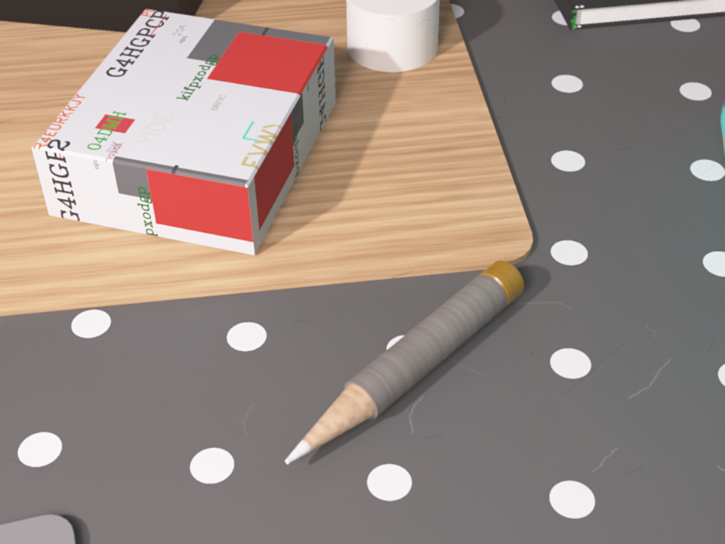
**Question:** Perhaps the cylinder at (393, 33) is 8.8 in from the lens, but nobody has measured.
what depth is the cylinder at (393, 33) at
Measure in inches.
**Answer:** roughly 16.6 in

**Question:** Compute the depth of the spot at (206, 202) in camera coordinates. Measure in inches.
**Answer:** roughly 13.7 in

